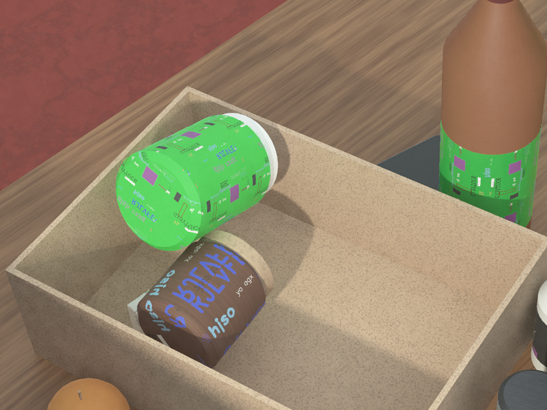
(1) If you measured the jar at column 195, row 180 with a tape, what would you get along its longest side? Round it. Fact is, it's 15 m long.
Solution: It looks closer to 15 cm, so I'd double-check that 15 m.
